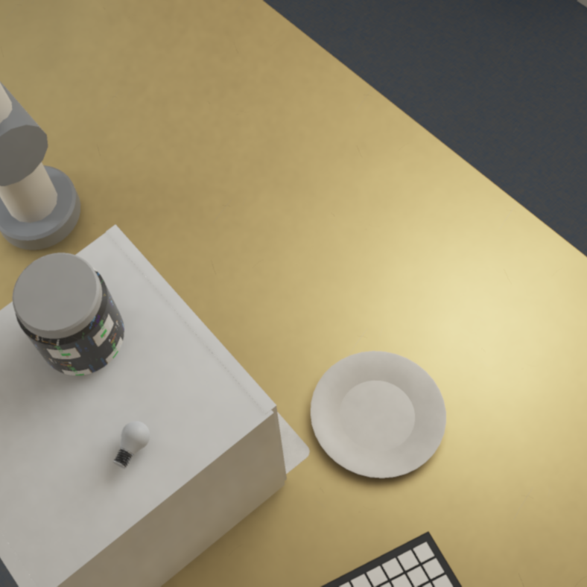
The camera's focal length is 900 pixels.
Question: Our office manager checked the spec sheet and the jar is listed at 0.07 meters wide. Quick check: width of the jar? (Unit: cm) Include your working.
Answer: Actual size = 7.0 cm (your figure)
There's nothing to calculate: the width is 7.0 cm.
